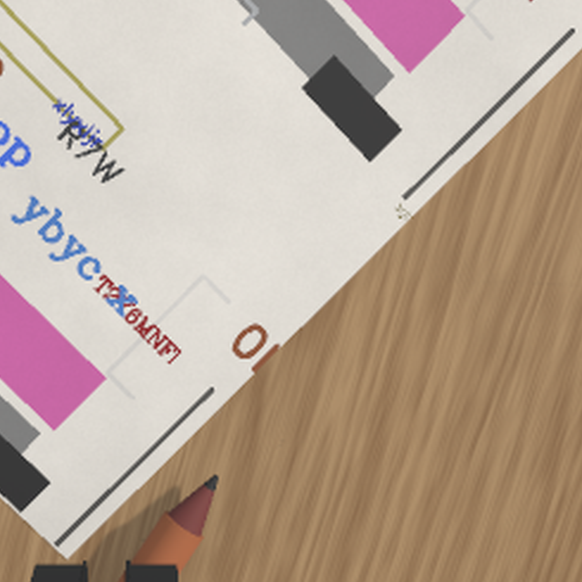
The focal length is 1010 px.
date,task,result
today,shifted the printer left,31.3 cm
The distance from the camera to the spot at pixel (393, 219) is 25.1 cm.
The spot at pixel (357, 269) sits 24.9 cm from the camera.
